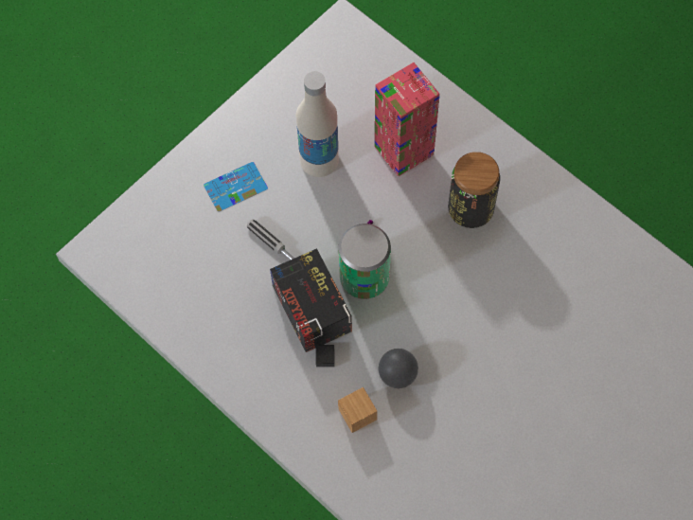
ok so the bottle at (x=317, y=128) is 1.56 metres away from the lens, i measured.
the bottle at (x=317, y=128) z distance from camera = 1.56 metres
